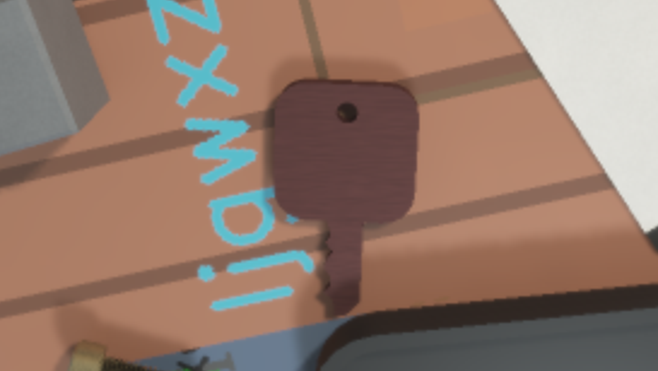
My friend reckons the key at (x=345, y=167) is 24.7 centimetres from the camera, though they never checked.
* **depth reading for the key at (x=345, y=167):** 22 centimetres
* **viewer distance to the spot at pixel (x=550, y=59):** 21.4 centimetres
